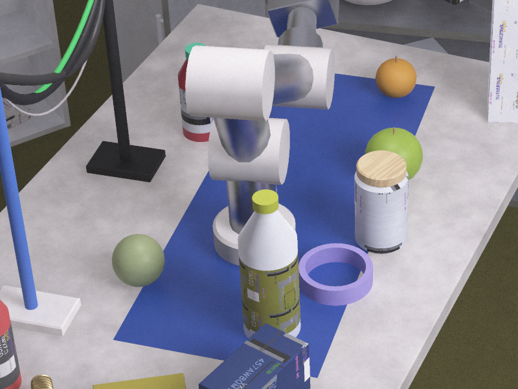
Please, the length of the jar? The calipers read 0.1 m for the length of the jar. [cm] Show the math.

Real size ≈ 10.0 cm (given)
So the length is 10.0 cm.
